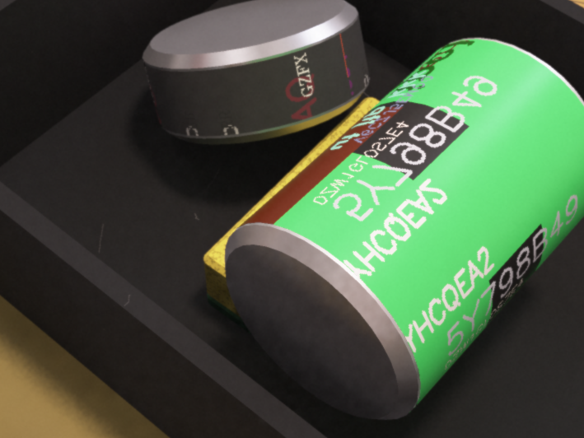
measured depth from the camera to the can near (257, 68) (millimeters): 390
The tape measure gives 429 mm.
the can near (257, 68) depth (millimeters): 429
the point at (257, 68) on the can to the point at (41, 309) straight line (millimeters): 126
